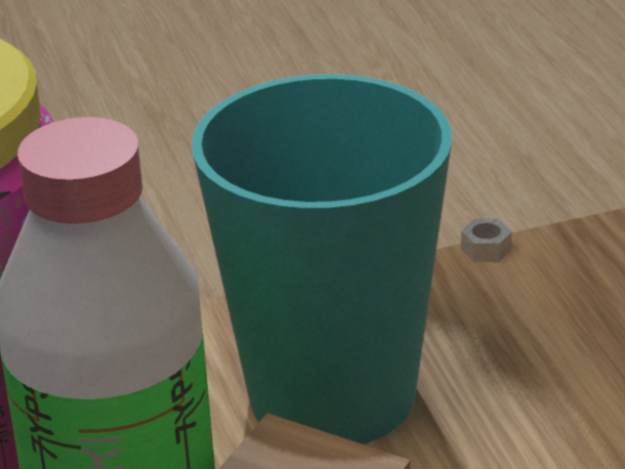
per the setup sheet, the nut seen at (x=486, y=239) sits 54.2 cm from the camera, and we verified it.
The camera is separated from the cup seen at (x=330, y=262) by 43.5 cm.
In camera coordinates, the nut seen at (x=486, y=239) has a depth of 54.2 cm.
